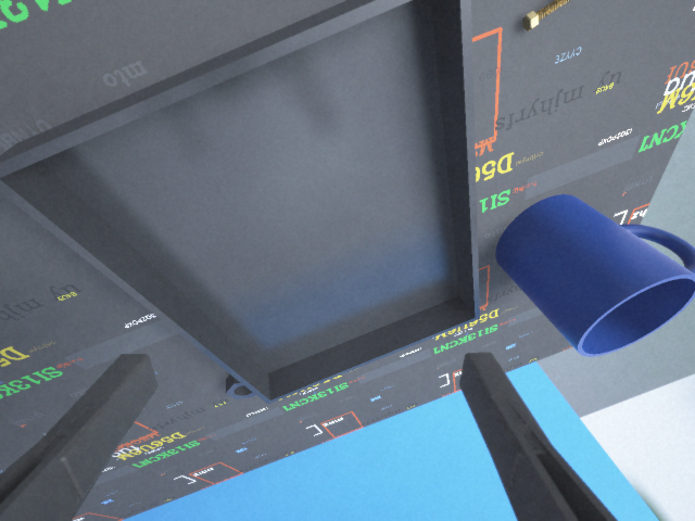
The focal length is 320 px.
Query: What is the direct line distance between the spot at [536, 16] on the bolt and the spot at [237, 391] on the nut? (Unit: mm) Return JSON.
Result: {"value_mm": 317}
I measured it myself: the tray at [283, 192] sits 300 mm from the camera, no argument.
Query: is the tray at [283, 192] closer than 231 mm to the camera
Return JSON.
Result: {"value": false}
